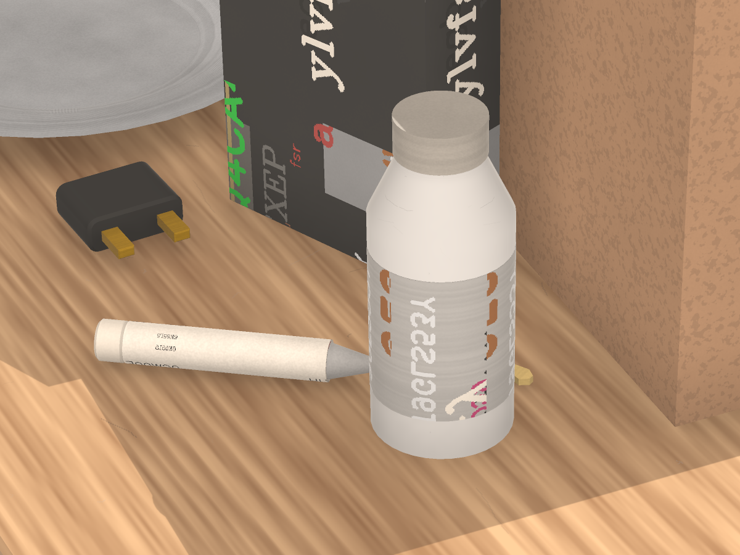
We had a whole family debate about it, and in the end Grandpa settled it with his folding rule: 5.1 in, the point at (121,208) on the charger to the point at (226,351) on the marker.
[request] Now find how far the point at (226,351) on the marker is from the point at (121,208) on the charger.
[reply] The point at (121,208) on the charger and the point at (226,351) on the marker are 5.1 in apart.
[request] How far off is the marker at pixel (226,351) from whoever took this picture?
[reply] Relative to the camera, the marker at pixel (226,351) sits at a depth of 50.7 in.
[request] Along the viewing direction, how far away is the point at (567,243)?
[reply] The camera is separated from the point at (567,243) by 52.1 in.
